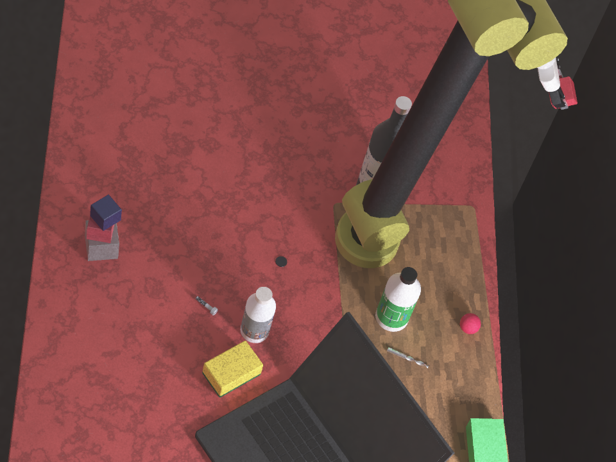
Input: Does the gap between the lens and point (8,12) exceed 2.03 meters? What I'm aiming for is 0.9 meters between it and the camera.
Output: Yes.
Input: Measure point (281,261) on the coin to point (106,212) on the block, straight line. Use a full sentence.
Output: The straight-line distance between point (281,261) on the coin and point (106,212) on the block is 0.37 meters.
